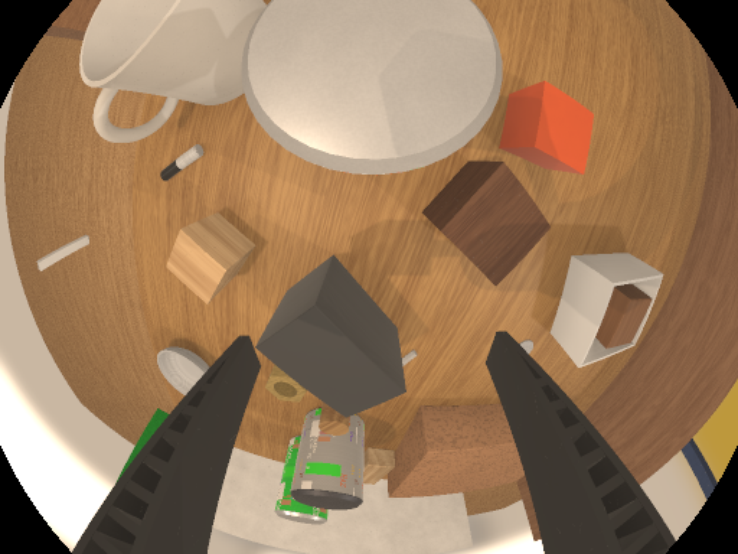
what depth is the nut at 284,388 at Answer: I'd say 9.3 in.
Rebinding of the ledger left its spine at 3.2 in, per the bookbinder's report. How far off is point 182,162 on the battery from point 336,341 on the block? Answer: About 6.8 in.
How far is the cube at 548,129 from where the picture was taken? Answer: Maybe 4 in.
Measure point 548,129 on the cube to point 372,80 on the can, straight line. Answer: approx 4.8 in
